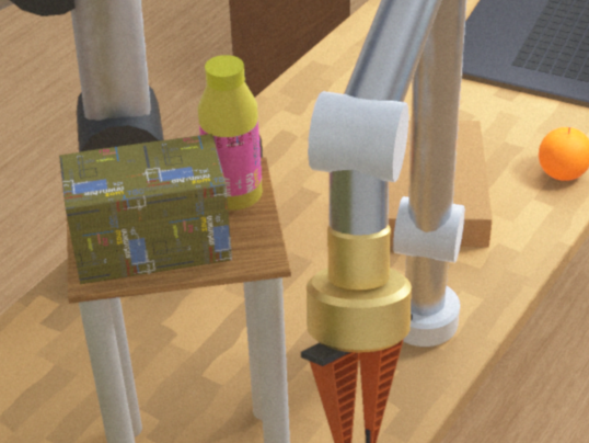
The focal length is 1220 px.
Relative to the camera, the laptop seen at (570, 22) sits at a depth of 1803 mm.
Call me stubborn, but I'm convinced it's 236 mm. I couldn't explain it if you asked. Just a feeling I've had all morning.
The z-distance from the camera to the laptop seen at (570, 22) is 1803 mm.
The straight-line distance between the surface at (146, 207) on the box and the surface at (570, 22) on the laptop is 1067 mm.
